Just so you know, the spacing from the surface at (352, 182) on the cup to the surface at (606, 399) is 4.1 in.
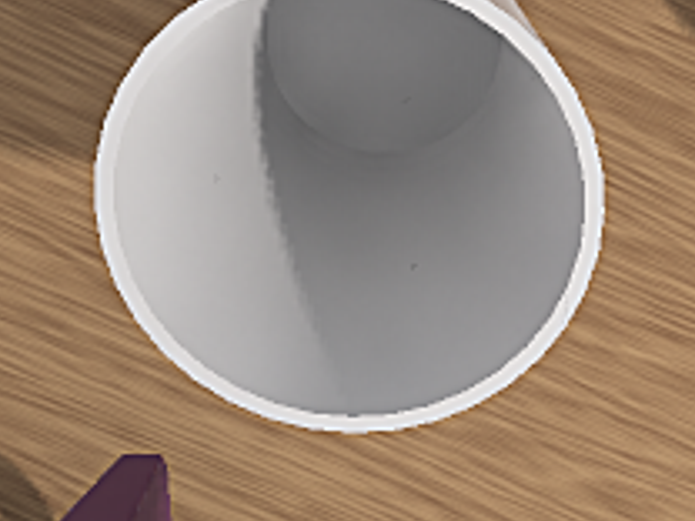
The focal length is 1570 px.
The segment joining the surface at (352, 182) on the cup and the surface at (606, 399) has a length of 4.1 in.
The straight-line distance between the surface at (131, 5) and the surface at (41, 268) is 3.2 in.
